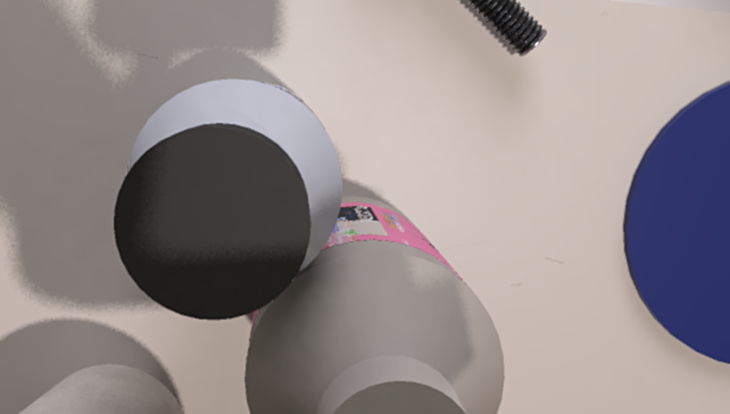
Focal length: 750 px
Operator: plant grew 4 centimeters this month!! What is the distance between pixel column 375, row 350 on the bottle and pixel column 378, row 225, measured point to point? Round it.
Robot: approximately 6 centimeters
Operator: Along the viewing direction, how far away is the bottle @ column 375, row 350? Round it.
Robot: approximately 15 centimeters
